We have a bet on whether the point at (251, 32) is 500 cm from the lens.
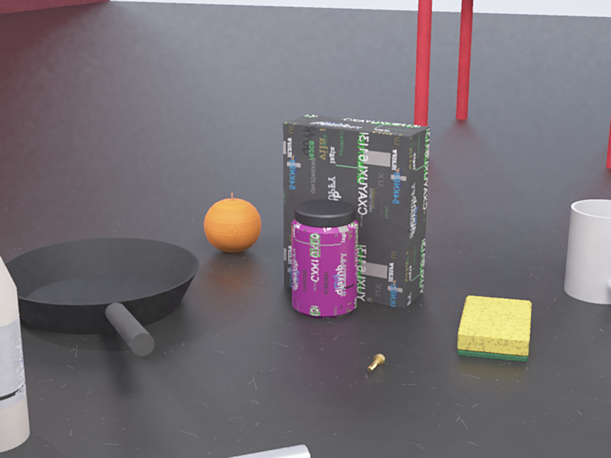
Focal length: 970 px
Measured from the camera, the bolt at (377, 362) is 99.8 cm away.
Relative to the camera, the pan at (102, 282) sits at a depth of 123.1 cm.
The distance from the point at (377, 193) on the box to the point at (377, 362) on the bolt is 22.5 cm.
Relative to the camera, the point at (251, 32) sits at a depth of 421.9 cm.
